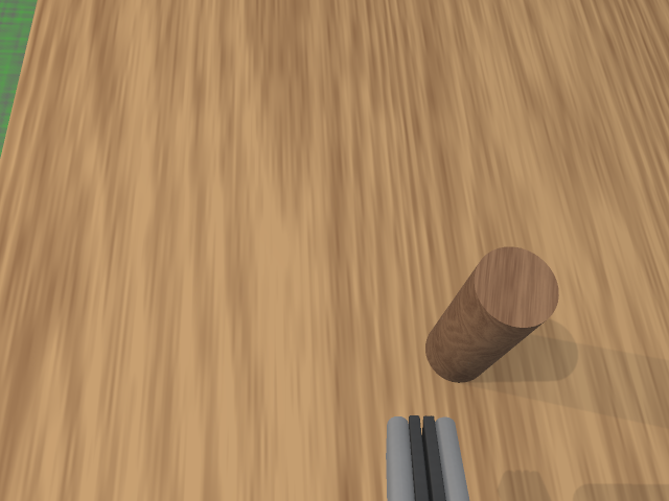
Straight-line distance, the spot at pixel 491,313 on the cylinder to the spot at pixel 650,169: 6 inches.
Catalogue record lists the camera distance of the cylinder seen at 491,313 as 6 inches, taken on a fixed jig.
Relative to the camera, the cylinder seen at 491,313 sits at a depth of 6 inches.
